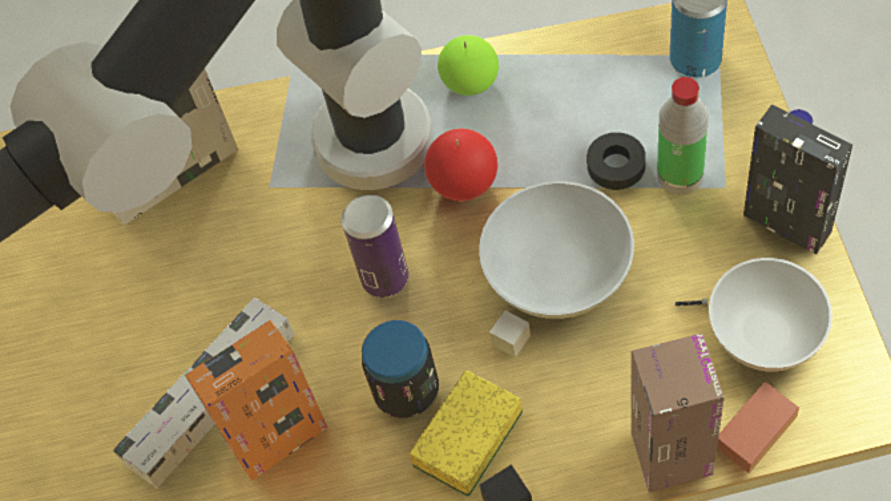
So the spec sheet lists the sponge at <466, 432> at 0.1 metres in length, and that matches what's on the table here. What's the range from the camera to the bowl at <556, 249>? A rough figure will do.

1.4 metres

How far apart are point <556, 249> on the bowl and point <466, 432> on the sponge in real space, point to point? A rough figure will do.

0.2 metres

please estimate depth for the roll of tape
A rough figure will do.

1.4 metres

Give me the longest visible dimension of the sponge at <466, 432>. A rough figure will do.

0.1 metres

